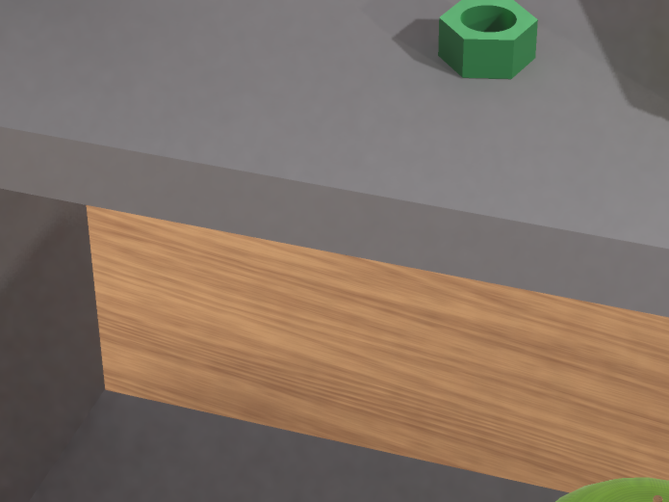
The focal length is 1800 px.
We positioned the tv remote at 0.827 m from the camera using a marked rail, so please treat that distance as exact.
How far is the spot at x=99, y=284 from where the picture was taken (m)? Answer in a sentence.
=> It's 0.743 m away.
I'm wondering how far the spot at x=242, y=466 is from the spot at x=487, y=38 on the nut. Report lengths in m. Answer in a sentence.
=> It comes to 0.27 m.
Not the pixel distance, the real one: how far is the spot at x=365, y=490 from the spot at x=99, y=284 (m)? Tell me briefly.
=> Roughly 0.177 m.
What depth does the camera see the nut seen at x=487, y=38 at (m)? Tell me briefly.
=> 0.398 m from the camera.
